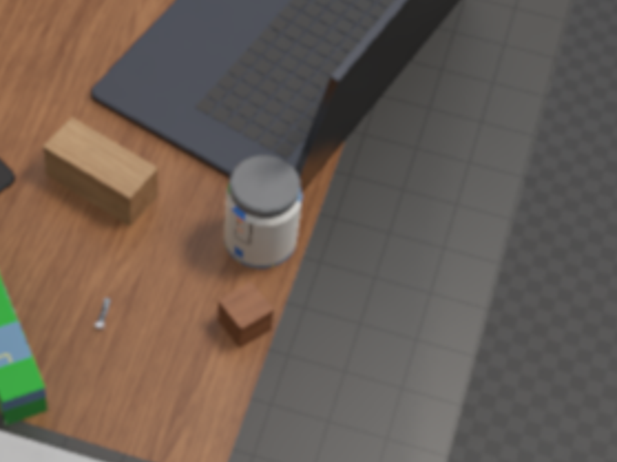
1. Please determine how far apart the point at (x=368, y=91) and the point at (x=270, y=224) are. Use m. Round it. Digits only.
0.2
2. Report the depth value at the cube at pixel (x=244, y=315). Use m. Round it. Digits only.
1.5
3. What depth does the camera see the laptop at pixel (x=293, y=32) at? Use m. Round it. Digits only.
1.7
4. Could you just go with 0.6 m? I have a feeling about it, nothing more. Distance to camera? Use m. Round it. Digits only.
1.7
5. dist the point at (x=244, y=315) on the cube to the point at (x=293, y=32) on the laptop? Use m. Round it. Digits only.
0.4
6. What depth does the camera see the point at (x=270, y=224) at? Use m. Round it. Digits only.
1.5
